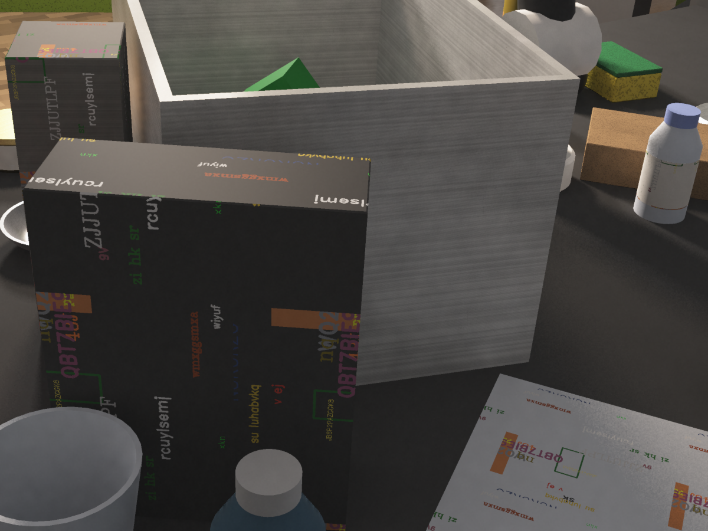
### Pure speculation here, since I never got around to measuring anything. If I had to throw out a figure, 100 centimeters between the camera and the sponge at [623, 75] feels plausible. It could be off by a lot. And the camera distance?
The depth is 117.9 centimeters.

